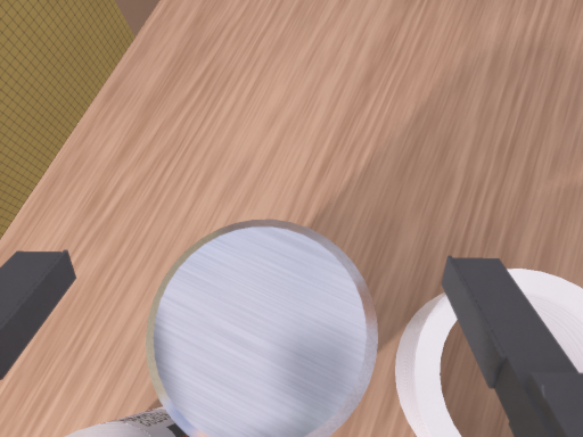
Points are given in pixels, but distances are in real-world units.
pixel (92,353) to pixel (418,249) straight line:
20 cm
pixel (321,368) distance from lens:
13 cm
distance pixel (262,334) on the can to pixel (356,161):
16 cm
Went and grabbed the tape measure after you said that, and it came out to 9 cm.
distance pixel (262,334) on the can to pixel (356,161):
9 cm
